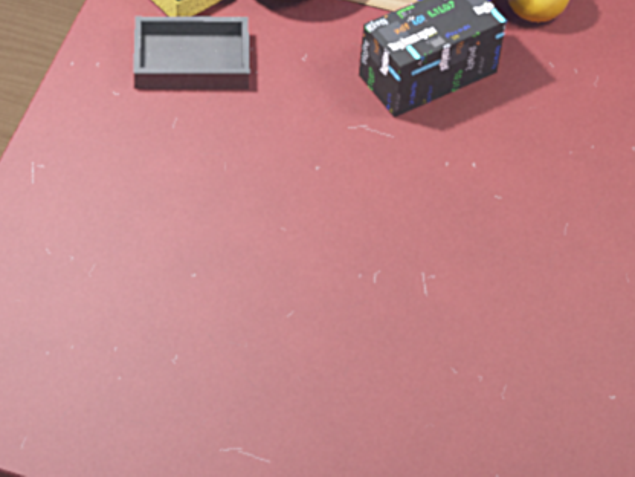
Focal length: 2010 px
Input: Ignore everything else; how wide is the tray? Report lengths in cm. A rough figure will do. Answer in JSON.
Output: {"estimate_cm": 11}
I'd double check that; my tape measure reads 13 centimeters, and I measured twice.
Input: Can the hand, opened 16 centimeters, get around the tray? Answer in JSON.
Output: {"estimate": true}
